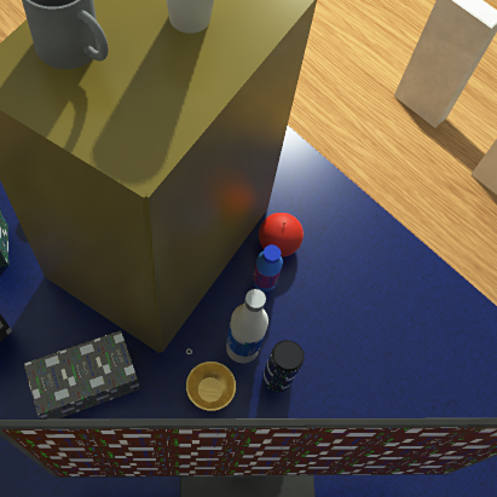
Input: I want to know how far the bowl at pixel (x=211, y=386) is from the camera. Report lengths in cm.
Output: The distance from the camera to the bowl at pixel (x=211, y=386) is 114.3cm.
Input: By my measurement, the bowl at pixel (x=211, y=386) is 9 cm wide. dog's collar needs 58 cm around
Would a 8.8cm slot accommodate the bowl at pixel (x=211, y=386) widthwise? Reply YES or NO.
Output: NO
